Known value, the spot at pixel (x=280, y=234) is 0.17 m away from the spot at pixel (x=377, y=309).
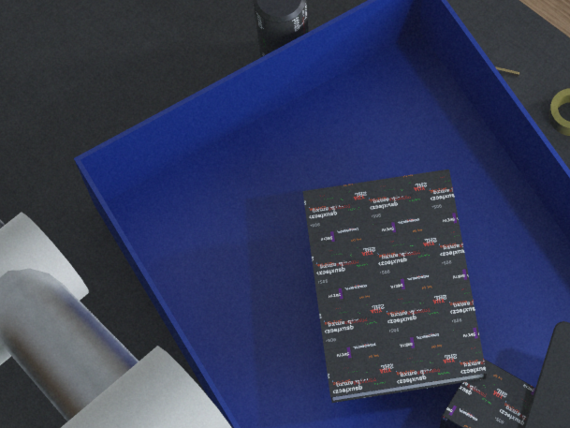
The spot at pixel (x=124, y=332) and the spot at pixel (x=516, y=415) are 0.41 m apart.
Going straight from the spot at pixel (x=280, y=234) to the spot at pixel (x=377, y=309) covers 0.17 m.
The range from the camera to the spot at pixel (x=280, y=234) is 1.62 m.
